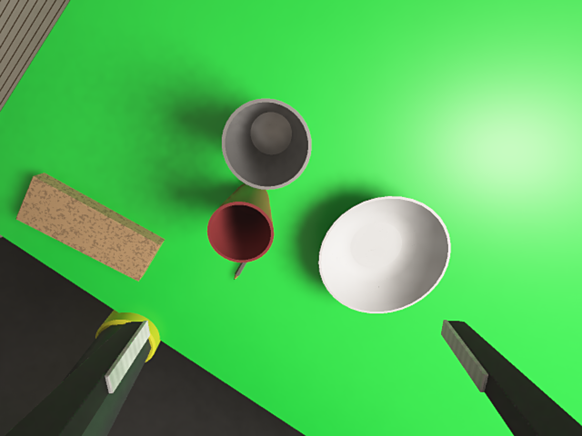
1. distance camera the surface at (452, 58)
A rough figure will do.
36 cm
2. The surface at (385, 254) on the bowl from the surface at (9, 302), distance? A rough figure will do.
70 cm
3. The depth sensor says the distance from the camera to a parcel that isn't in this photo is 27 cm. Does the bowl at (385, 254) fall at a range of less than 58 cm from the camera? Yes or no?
Yes
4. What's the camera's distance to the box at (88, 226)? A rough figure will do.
40 cm
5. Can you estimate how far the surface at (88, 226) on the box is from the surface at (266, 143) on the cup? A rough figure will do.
26 cm
